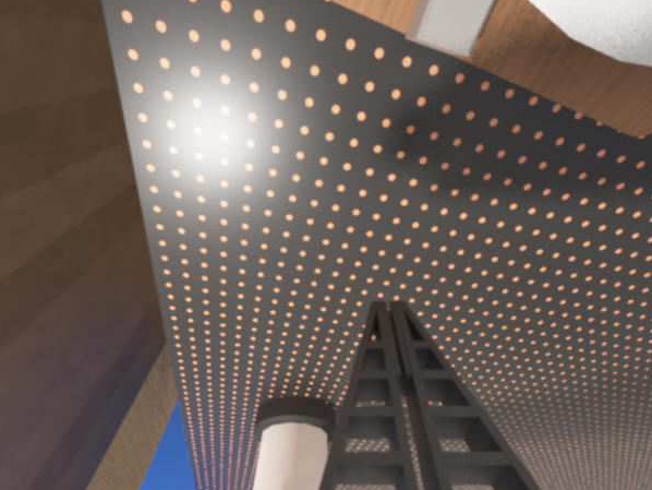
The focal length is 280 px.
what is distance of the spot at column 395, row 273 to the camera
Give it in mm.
183 mm
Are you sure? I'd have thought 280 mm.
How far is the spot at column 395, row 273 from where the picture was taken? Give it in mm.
183 mm
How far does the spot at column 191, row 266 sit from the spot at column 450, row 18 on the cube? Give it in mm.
181 mm
